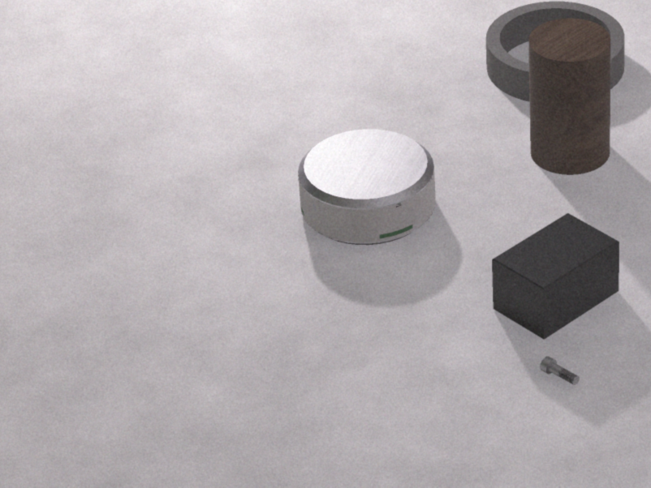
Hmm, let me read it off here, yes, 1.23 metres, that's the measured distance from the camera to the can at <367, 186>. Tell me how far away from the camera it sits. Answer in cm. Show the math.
Depth = 123.0 cm (as stated)
So the depth is 123.0 cm.
